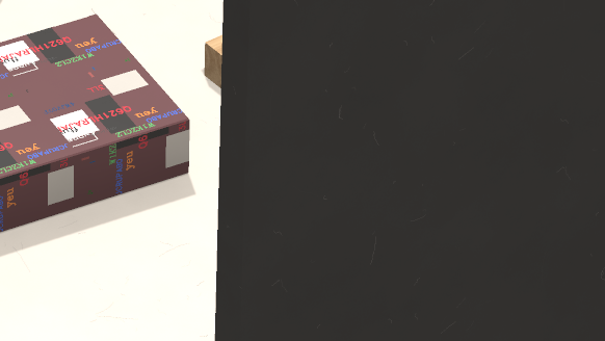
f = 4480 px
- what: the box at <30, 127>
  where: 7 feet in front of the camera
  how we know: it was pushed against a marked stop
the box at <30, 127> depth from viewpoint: 7 feet
